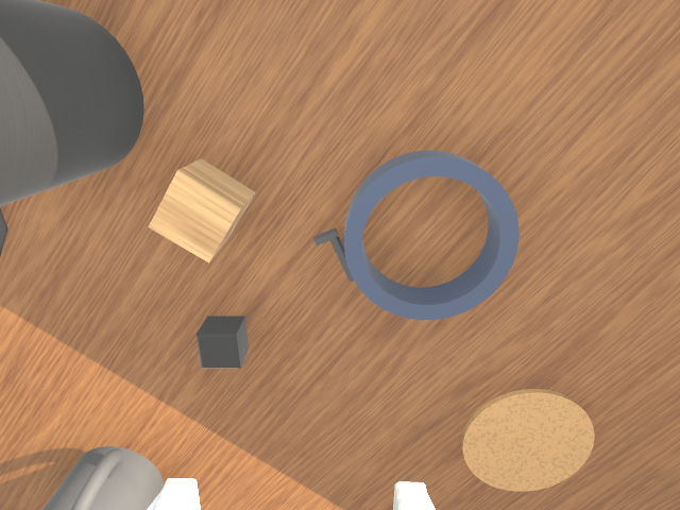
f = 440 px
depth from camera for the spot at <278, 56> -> 23.2 centimeters
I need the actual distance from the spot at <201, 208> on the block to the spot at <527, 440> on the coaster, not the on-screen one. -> 27.6 centimeters
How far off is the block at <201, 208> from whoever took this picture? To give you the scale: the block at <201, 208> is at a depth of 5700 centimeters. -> It looks closer to 22.6 centimeters, so I'd double-check that 5700 centimeters.
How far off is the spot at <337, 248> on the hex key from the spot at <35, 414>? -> 26.7 centimeters
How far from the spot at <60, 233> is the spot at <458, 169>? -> 24.4 centimeters
